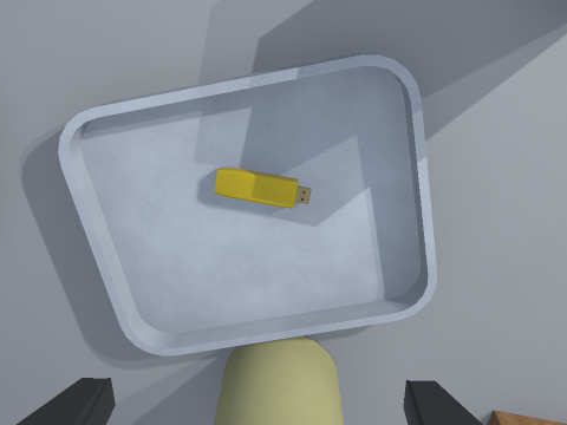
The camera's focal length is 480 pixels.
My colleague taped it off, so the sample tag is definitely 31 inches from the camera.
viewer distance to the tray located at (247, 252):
10 inches
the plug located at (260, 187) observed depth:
9.2 inches
